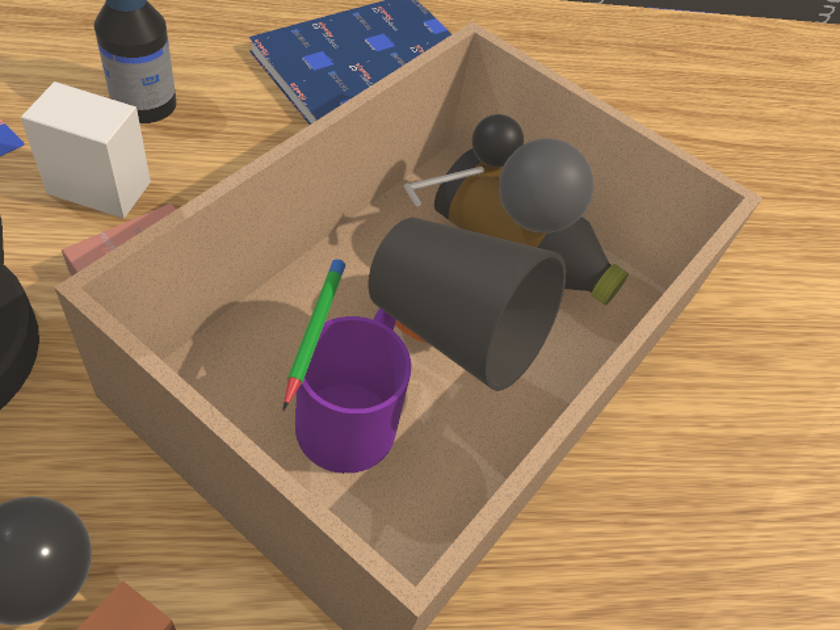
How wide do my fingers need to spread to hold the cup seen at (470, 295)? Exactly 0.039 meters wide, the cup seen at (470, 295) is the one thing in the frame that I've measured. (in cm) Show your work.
Actual size = 3.9 cm (your figure)
No estimate is needed, so the answer is 3.9 cm.
